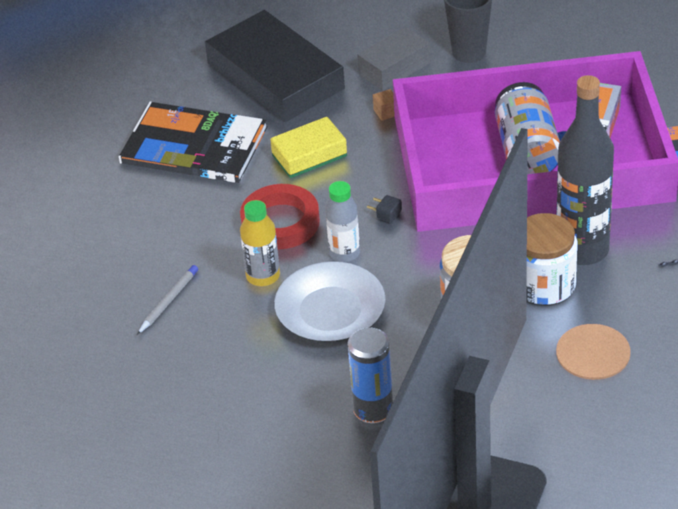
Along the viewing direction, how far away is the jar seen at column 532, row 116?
2.96 m.
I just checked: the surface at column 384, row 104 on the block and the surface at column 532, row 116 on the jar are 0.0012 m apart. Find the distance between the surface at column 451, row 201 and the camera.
2.89 m.
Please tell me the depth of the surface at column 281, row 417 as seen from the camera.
2.68 m.
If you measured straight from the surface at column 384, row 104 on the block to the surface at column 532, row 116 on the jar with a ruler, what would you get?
0.0012 m can't be right. It looks like about 0.25 m.
